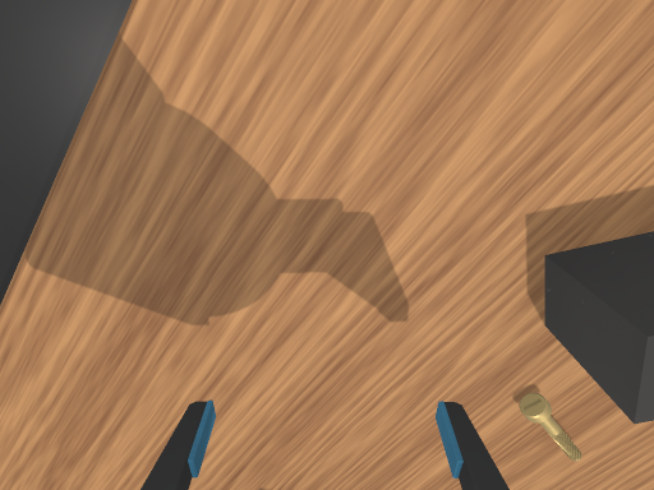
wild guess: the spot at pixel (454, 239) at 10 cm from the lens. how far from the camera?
12.8 cm
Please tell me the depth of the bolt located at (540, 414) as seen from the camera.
15 cm
